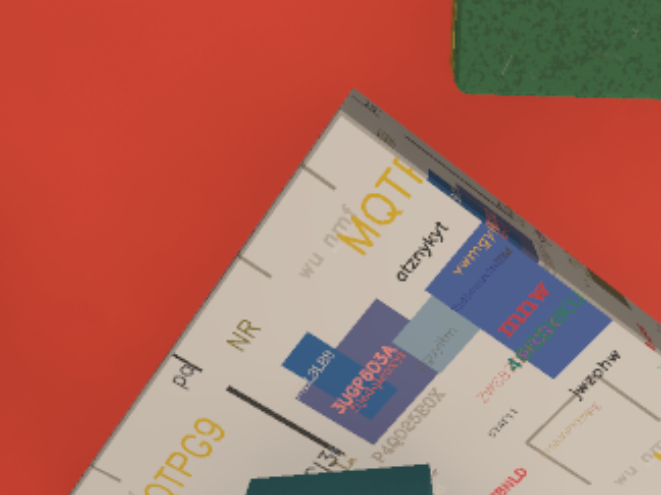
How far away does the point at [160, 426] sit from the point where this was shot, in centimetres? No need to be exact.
18cm
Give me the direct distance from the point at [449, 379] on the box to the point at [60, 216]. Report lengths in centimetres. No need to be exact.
11cm
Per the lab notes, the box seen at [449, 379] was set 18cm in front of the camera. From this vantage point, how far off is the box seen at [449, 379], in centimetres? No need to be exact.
18cm
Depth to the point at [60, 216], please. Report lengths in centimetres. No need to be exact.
21cm
